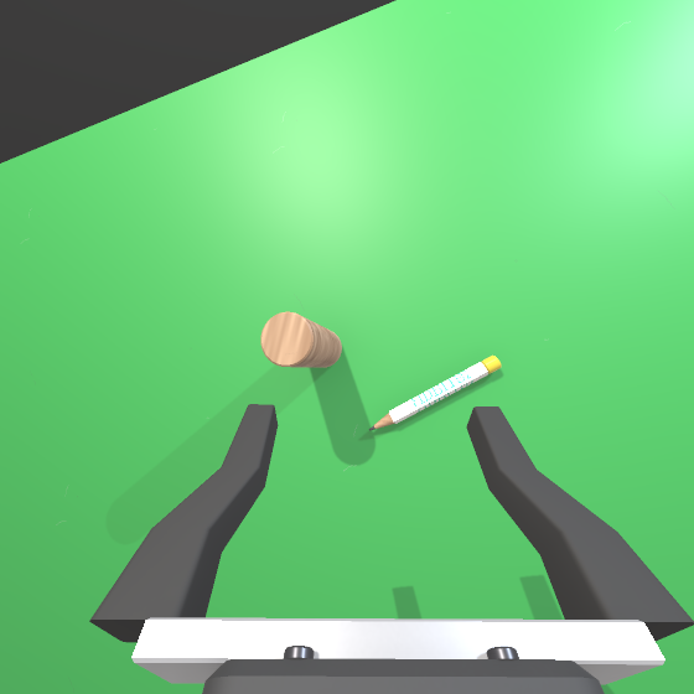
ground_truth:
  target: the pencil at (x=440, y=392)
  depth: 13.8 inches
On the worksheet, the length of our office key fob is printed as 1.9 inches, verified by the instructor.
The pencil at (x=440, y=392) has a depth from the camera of 13.8 inches.
